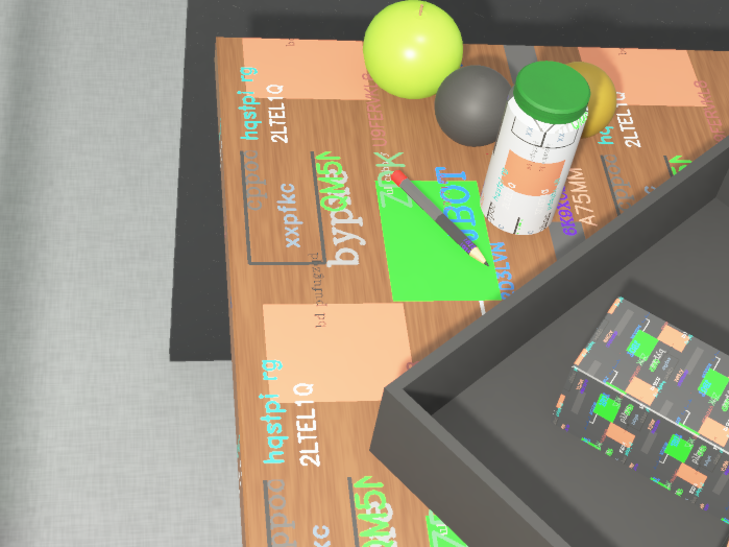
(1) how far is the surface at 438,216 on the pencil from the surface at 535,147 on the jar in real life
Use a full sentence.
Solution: As the crow flies, the surface at 535,147 on the jar to the surface at 438,216 on the pencil is 109 mm.
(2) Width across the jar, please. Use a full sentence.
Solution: The true width of the jar is 58 mm.
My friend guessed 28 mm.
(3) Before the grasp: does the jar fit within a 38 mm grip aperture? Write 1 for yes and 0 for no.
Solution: 0
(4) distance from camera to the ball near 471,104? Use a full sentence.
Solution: The depth at the ball near 471,104 is 1168 mm.
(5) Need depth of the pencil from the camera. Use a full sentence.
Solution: The pencil is at a depth of 1145 mm.
